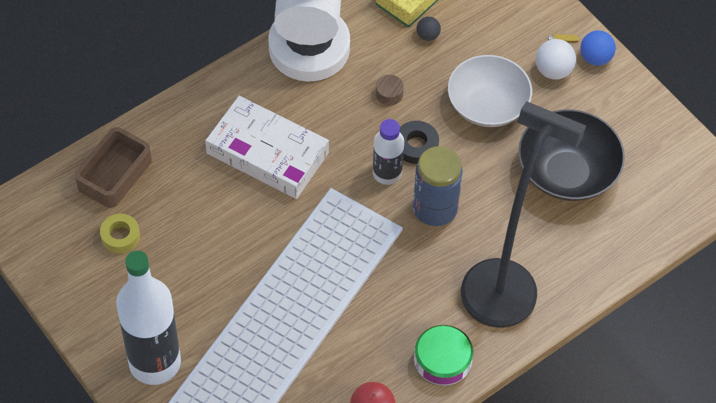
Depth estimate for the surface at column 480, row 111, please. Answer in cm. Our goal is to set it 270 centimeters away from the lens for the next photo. 286 centimeters
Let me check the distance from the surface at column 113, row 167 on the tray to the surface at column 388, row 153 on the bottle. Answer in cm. 43 centimeters
